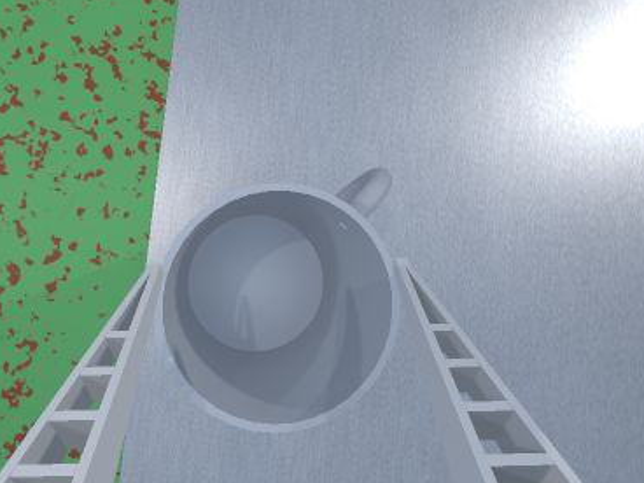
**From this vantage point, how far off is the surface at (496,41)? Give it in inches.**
11.9 inches

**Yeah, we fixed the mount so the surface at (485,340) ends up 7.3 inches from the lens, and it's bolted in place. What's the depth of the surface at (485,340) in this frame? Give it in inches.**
7.3 inches

